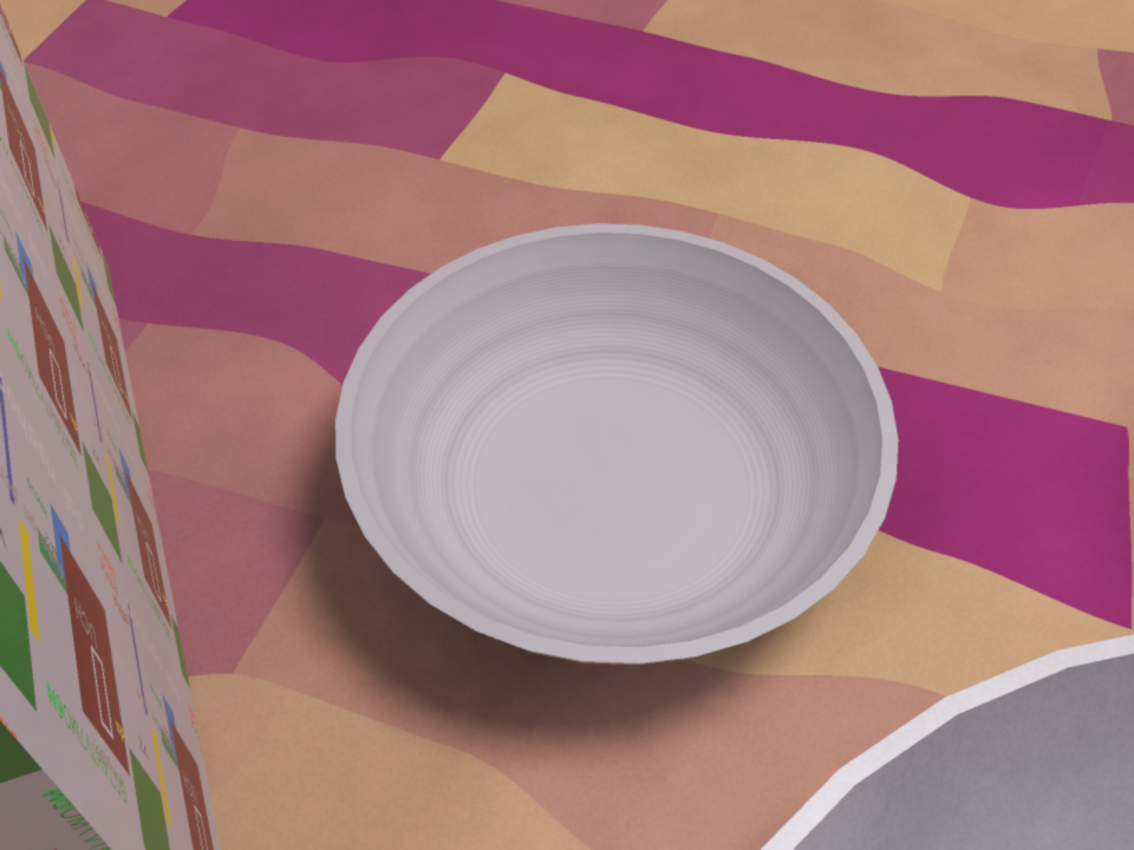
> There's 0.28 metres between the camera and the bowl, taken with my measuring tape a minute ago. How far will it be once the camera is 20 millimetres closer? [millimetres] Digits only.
260
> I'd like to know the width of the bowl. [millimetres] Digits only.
118
